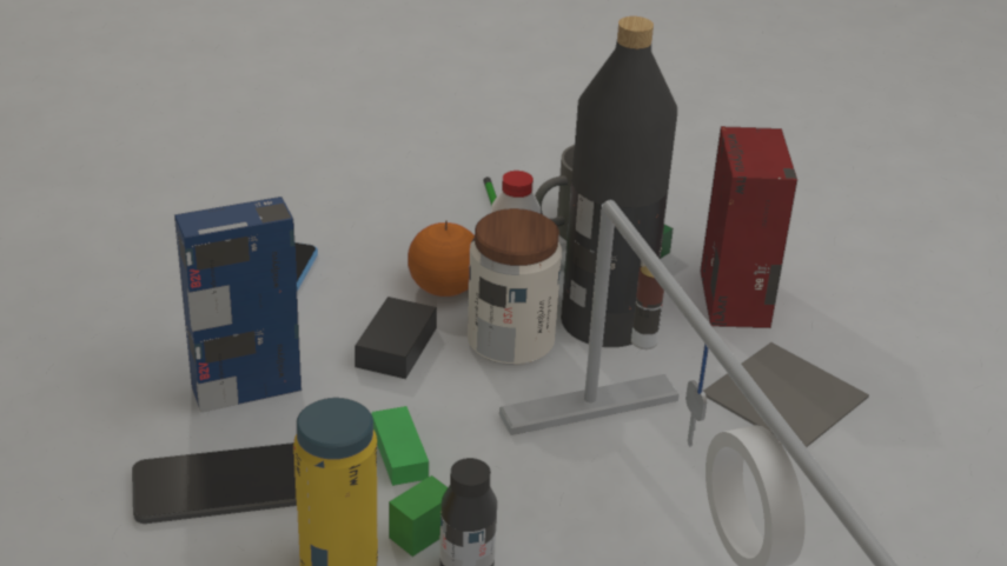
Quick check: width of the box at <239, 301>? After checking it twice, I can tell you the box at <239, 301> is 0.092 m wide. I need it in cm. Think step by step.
Real span ≈ 9.2 cm, as given
So the width is 9.2 cm.
